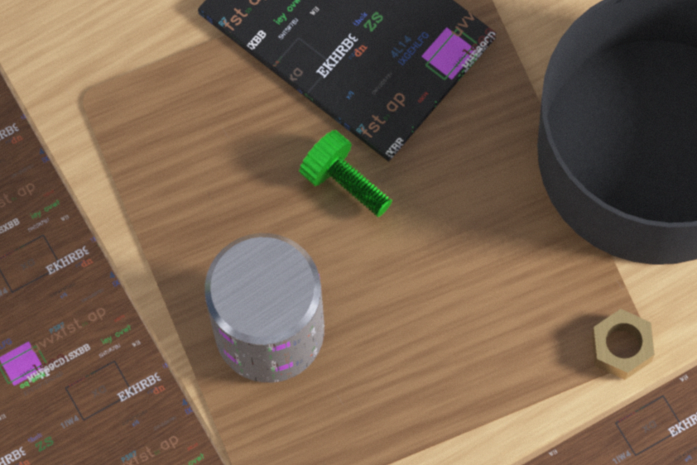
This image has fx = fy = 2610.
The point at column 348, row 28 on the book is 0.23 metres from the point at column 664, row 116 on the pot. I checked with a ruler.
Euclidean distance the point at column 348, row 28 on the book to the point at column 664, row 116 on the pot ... 0.23 metres.
